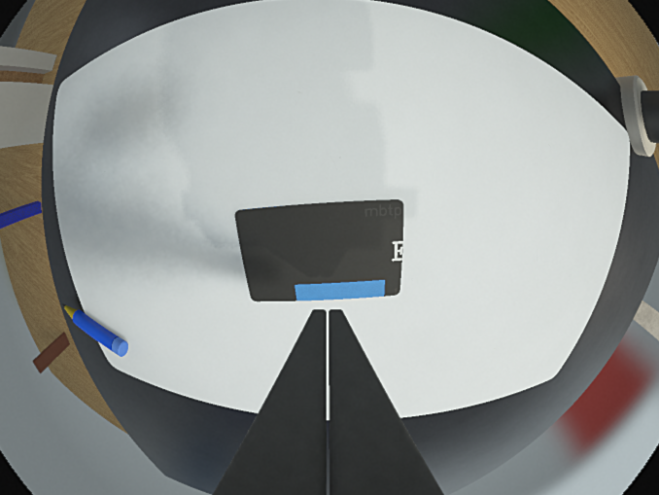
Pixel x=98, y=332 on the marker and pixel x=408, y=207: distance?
about 10.8 inches
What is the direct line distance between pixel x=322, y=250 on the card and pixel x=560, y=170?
about 6.7 inches
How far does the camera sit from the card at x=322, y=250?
about 4.8 inches
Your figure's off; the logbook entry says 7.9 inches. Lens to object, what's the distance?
7.9 inches
